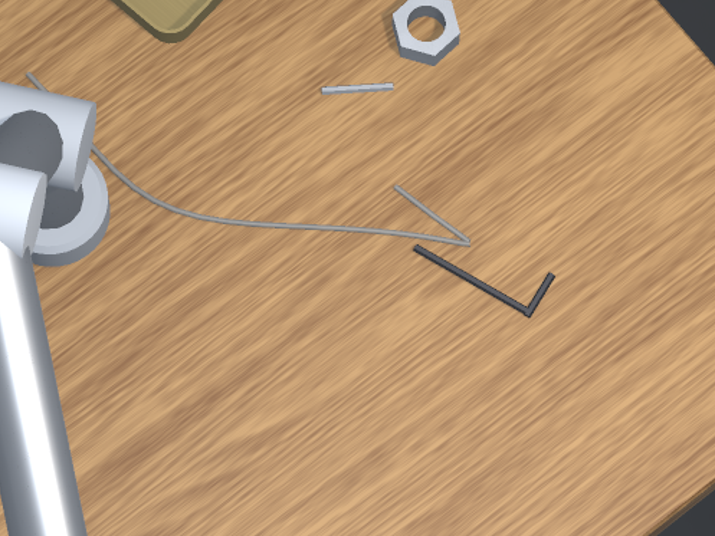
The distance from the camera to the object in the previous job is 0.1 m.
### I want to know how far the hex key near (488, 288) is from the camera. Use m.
~2.52 m.

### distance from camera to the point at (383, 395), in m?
~2.5 m.

